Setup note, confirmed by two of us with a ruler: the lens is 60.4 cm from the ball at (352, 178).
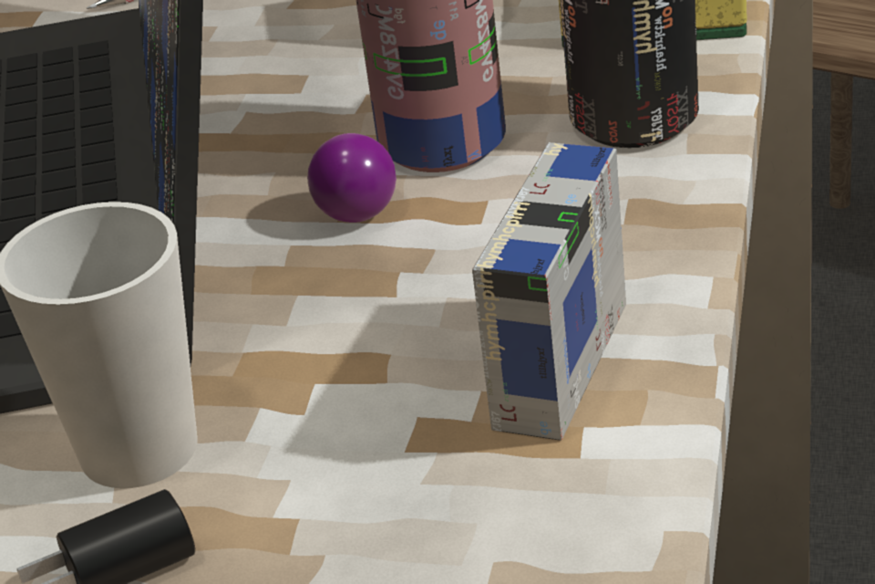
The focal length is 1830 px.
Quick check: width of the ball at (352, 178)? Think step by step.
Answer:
Depth = 60.4 cm (given)
Opposite edges: (312, 197), (391, 157)
Size in pixels = √((391 − 312)² + (197 − 157)²) = 89 px
True size = depth × size in pixels / focal length = 60.4 × 89 / 1830 = 2.9 cm
